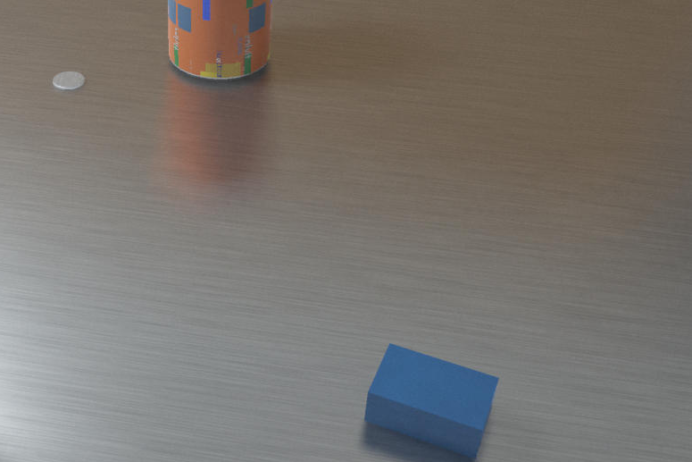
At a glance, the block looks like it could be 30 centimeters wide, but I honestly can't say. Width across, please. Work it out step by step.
Distance: about 48.1 cm
Edge pixels: (372, 381), (488, 418)
Size in pixels = sqrt((488 - 372)^2 + (418 - 381)^2) = 122 px
Focal length: about 1050 px
Physical size = distance * size in pixels / focal length = 48.1 * 122 / 1050 = 5.6 cm
